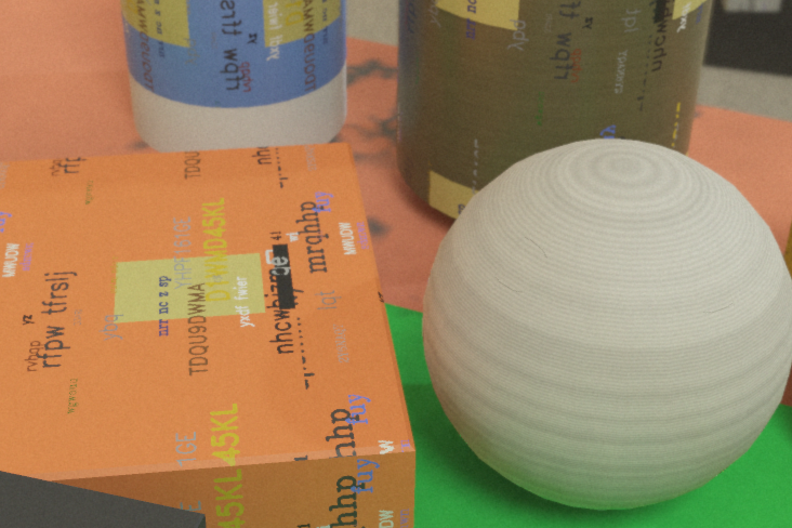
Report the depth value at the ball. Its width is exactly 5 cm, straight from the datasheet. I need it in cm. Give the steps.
Actual span ≈ 5.0 cm (given)
Edges: (458, 218), (762, 431)
Span in pixels = √((762 − 458)² + (431 − 218)²) = 371 px
Focal length ≈ 1400 px
Distance = focal length × actual span ÷ span in pixels = 1400 × 5.0 ÷ 371 = 18.9 cm
